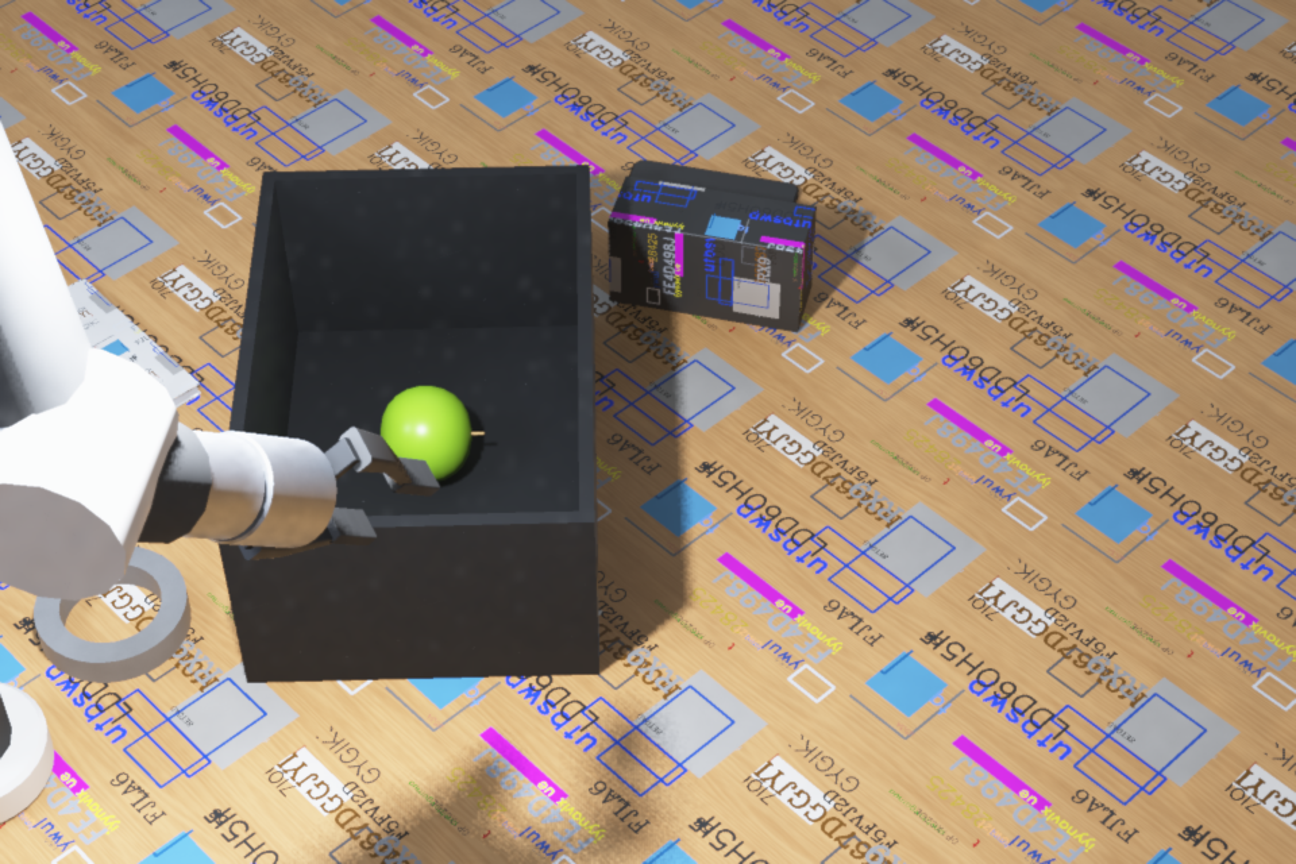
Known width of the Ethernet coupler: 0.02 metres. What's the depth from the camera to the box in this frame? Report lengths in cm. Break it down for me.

Physical span ≈ 10.7 cm
Edge pixels: (699, 315), (719, 191)
Apparent span = √((719 - 699)² + (315 - 191)²) = 126 px
Focal length ≈ 2390 px
Depth = focal length × physical span / apparent span = 2390 × 10.7 / 126 = 203.0 cm
